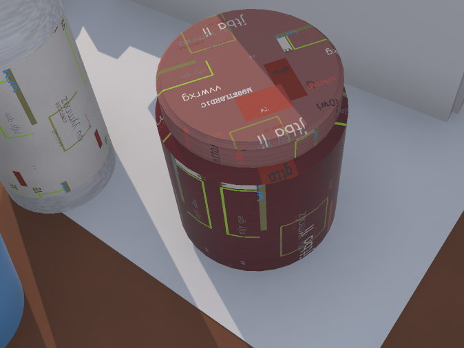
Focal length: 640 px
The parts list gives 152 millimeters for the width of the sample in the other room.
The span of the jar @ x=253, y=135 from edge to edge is 70 millimeters.
